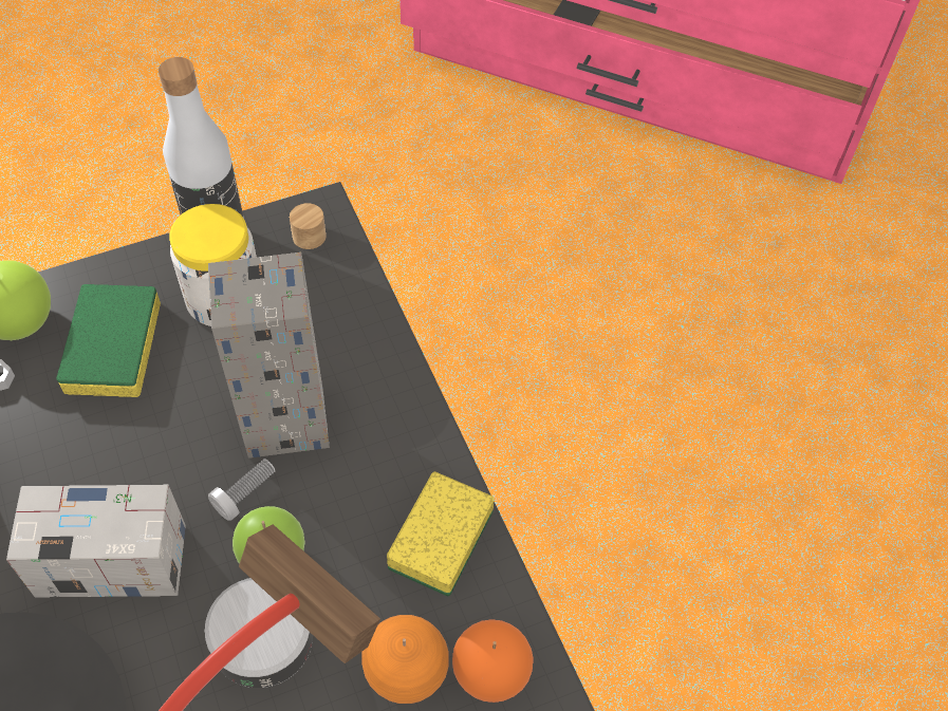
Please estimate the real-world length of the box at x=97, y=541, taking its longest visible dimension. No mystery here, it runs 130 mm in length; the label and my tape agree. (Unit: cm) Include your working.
Actual size ≈ 13.0 cm, as given
So the length is 13.0 cm.
